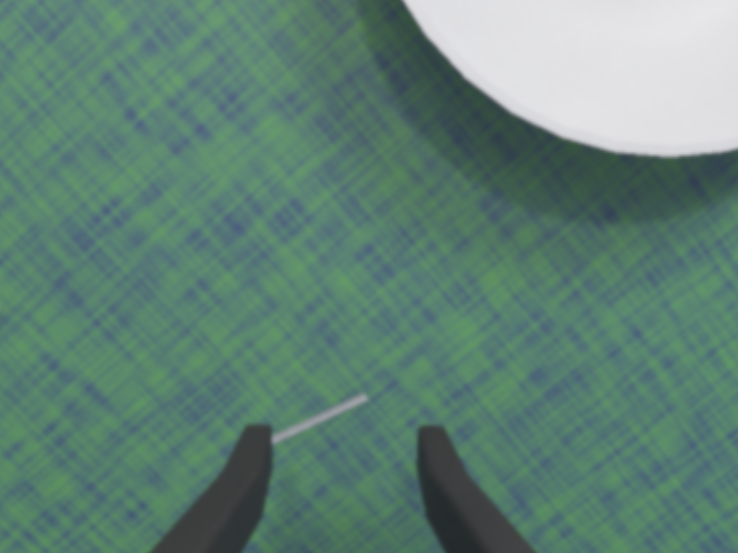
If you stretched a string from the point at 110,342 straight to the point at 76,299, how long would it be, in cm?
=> 2
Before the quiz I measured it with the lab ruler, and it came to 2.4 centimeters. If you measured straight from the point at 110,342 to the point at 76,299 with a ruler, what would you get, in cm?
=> 2.4
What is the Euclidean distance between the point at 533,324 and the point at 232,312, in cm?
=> 13.7
